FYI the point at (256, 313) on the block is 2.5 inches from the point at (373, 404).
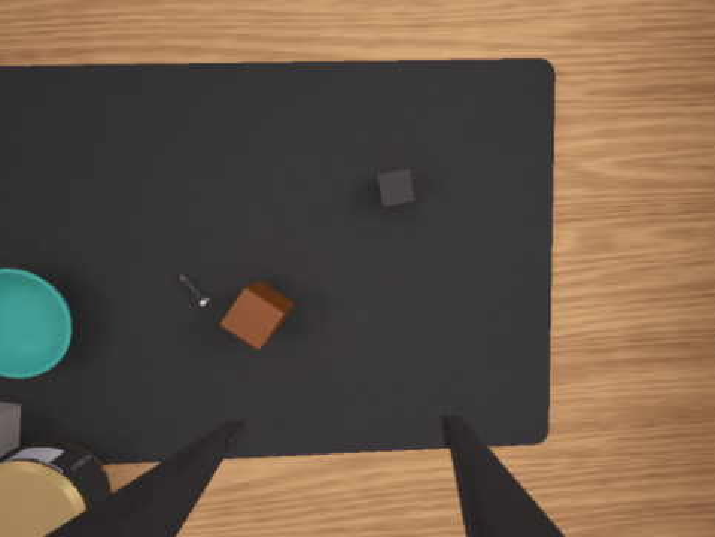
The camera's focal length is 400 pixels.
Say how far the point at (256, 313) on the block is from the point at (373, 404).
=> 2.5 inches
